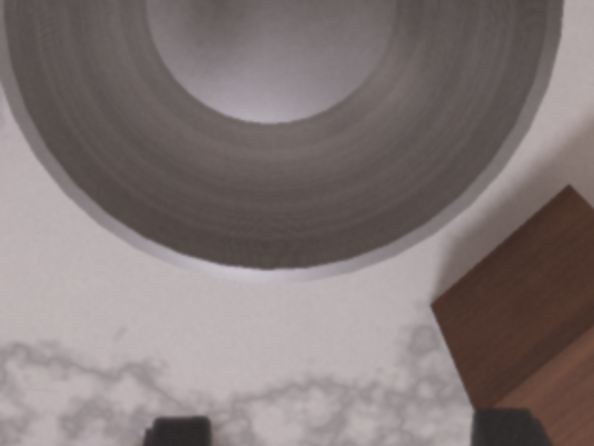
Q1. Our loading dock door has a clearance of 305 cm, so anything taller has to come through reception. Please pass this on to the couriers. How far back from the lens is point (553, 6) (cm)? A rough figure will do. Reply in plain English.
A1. 14 cm, roughly.

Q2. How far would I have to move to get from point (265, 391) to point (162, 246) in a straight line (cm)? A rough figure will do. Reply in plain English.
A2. approx 7 cm

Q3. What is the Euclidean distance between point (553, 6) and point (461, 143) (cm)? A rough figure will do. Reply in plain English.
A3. Estimated: 3 cm.

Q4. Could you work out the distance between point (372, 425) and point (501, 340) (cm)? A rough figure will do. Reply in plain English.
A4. Around 6 cm.

